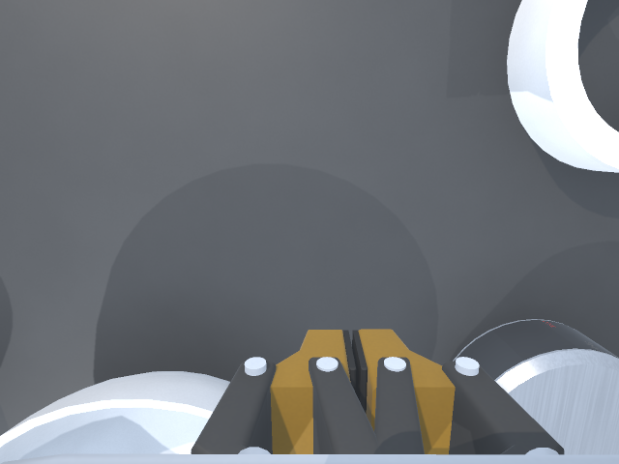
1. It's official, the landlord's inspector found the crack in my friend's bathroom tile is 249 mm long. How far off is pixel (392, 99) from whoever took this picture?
Maybe 152 mm.
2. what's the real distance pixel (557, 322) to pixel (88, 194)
Around 222 mm, point to point.
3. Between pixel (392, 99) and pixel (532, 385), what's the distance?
Around 129 mm, point to point.
